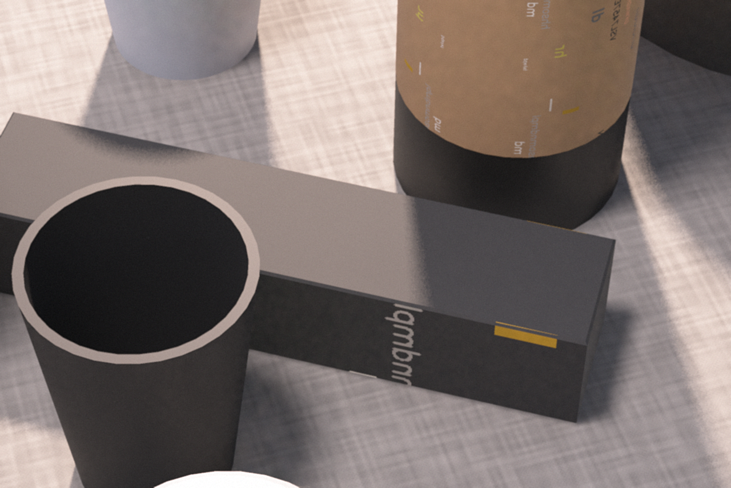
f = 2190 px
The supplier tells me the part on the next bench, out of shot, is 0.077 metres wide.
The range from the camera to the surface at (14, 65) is 0.76 metres.
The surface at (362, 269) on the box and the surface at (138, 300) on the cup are 0.067 metres apart.
